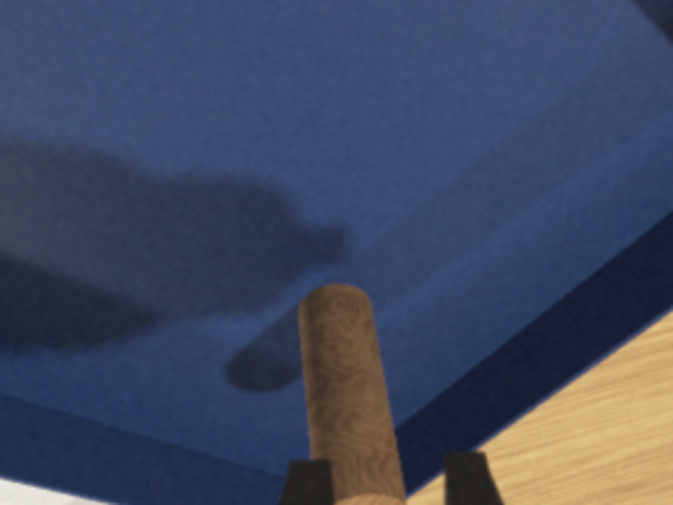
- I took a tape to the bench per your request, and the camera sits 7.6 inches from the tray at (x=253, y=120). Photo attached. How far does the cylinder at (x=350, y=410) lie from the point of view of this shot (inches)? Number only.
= 7.8
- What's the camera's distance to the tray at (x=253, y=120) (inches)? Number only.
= 7.6
